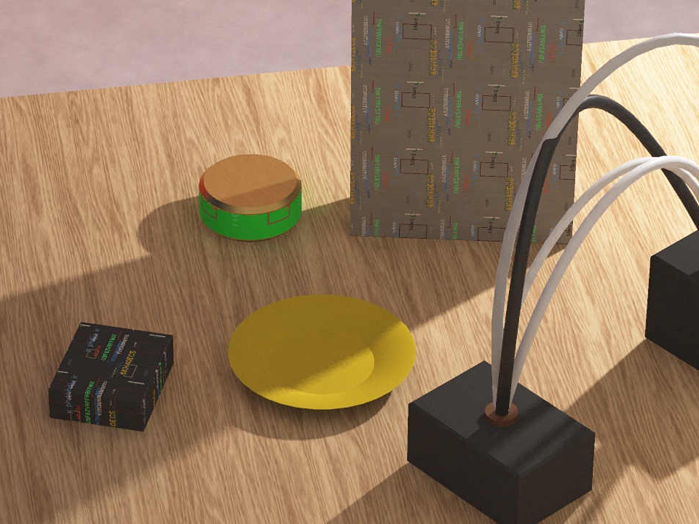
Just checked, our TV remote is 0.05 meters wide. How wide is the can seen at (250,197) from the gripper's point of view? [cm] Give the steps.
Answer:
Distance from the camera ≈ 281.2 cm
Endpoints: (199, 197), (301, 197)
Apparent span = 301 - 199 = 102 px
Focal length ≈ 3420 px
True span = distance from the camera · apparent span / focal length = 281.2 · 102 / 3420 = 8.4 cm
